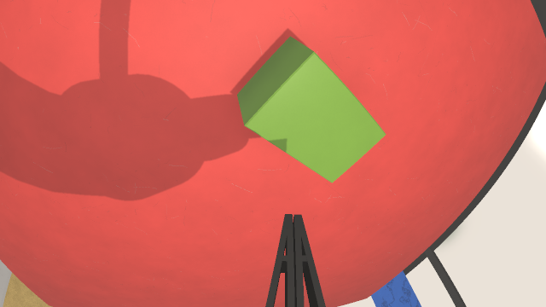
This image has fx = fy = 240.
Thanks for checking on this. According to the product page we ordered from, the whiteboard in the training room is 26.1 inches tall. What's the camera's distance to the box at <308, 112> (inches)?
6.1 inches
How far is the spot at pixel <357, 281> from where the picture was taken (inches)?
22.9 inches
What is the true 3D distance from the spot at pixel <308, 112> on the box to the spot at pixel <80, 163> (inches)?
8.6 inches
